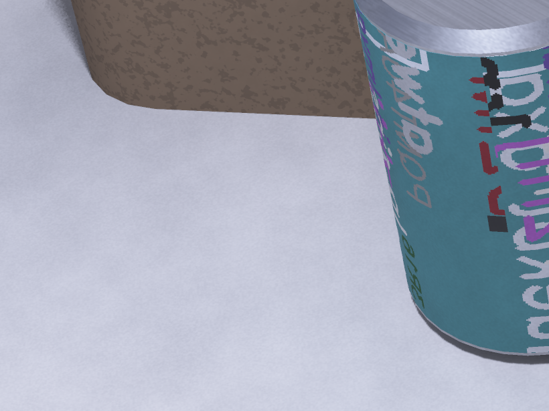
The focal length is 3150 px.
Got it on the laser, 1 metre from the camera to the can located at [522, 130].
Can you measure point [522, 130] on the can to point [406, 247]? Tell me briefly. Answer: Straight line: 0.091 metres.
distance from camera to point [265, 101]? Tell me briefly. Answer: Depth: 1.19 metres.
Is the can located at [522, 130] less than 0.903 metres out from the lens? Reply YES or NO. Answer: NO
